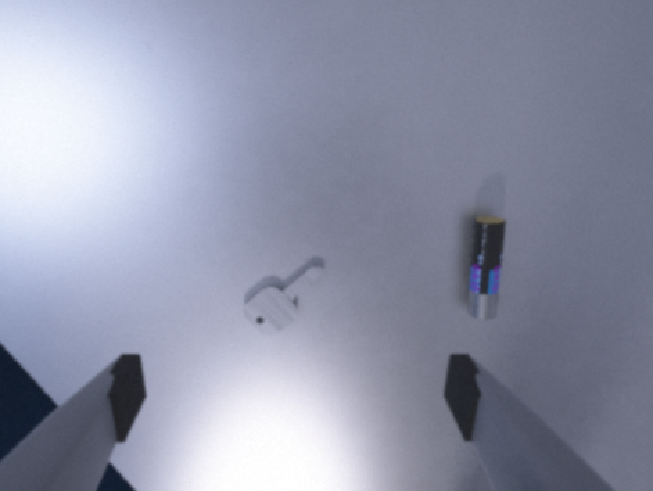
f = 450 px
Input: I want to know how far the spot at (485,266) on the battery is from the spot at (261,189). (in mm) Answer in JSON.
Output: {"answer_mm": 114}
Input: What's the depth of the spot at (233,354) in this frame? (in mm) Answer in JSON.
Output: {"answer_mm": 240}
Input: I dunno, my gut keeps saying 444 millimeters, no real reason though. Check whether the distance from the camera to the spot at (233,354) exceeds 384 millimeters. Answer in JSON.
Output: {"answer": false}
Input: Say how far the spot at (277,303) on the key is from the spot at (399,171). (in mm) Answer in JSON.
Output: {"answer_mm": 89}
